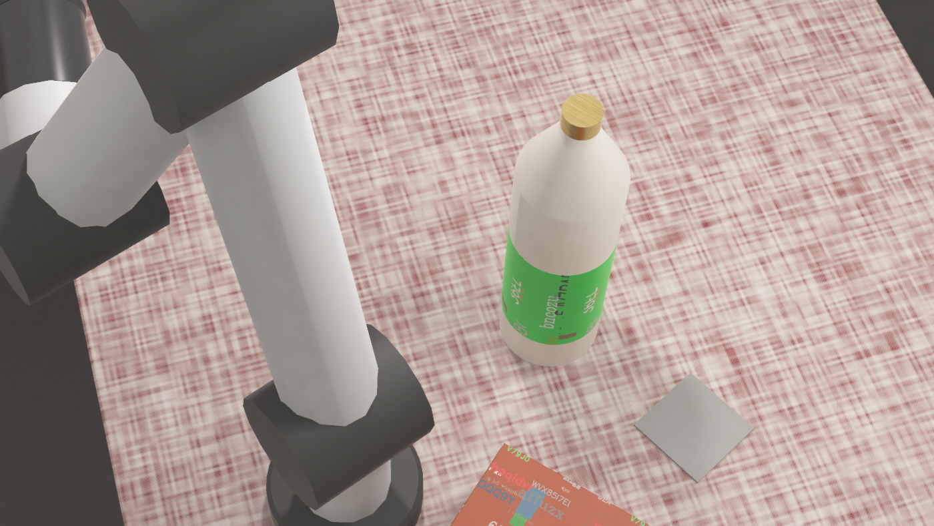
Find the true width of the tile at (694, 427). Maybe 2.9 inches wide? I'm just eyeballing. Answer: 2.8 inches
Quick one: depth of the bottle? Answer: 44.6 inches
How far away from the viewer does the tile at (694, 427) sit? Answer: 50.6 inches
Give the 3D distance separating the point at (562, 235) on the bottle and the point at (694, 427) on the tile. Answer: 10 inches
